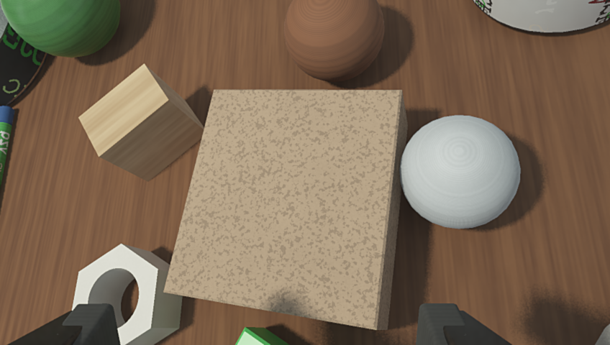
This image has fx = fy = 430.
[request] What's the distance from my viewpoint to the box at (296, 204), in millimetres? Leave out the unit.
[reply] 153
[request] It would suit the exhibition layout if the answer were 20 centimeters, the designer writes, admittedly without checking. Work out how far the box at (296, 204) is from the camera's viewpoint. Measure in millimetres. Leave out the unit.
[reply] 153
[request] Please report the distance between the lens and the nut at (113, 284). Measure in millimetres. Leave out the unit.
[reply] 190
